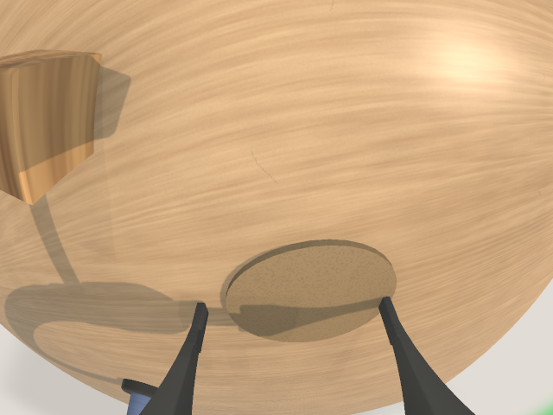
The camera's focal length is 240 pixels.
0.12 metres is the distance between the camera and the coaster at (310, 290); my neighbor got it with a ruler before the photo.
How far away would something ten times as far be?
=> 1.2 metres
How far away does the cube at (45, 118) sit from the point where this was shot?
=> 0.042 metres
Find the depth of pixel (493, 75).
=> 0.061 metres
